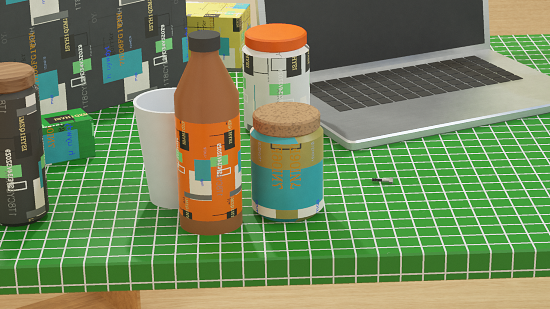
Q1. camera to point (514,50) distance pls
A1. 1.79 meters

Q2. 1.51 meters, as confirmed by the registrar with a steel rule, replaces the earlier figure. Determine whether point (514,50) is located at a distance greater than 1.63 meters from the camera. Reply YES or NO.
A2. NO

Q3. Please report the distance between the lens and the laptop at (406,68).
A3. 1.42 meters

